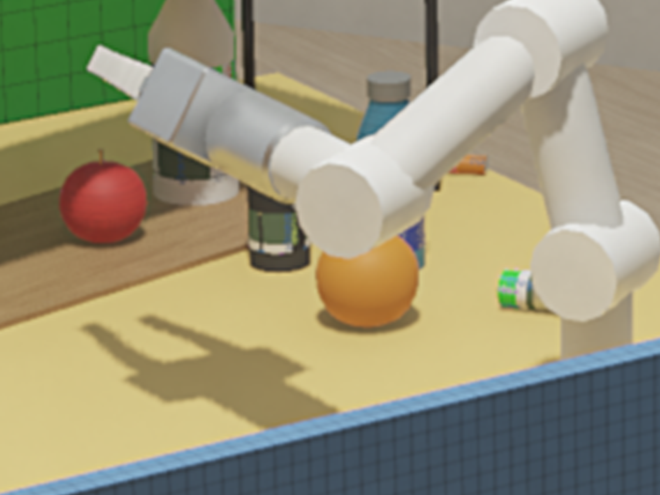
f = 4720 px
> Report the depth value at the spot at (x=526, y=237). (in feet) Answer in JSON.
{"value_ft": 10.9}
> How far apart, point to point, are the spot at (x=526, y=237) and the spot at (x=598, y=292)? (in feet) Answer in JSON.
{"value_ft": 1.5}
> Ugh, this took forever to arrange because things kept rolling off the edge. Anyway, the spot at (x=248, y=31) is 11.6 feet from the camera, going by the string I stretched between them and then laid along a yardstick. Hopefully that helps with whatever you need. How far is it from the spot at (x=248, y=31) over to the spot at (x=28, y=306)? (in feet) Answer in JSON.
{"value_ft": 1.4}
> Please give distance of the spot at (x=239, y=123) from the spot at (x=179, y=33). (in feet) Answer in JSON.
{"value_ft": 1.6}
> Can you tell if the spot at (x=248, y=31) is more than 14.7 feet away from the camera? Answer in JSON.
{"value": false}
